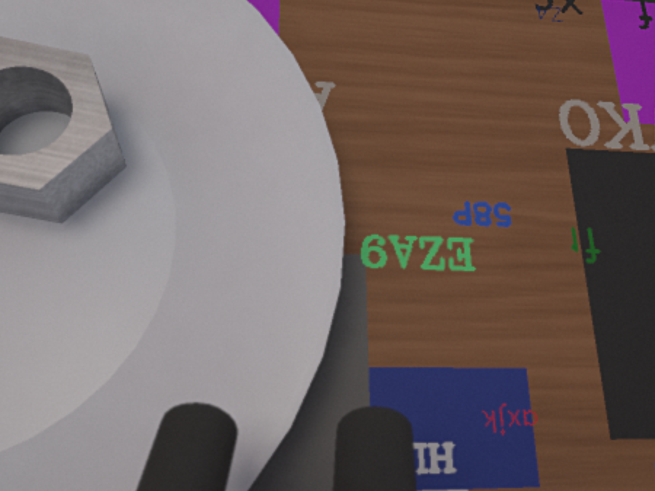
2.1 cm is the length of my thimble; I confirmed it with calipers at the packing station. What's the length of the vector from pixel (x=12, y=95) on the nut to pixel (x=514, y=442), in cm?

15.8

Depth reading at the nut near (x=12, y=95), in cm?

17.7

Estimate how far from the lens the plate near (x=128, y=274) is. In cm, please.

17.3

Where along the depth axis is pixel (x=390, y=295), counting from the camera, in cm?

18.2

